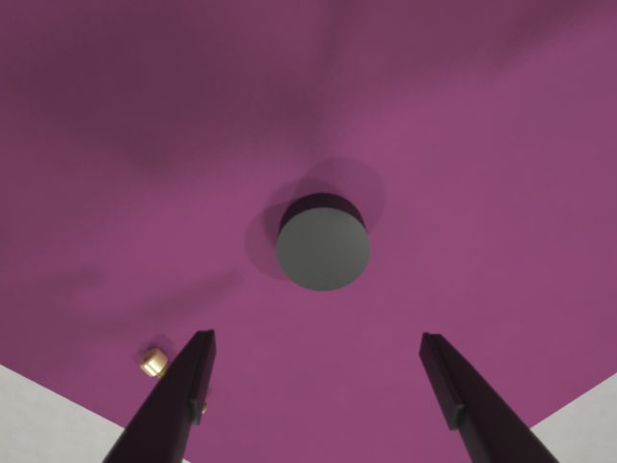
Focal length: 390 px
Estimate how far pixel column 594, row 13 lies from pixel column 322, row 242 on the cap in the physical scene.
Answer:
15 centimeters
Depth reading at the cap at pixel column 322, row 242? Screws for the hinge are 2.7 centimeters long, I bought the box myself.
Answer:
19.5 centimeters
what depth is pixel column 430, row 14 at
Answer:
17.4 centimeters
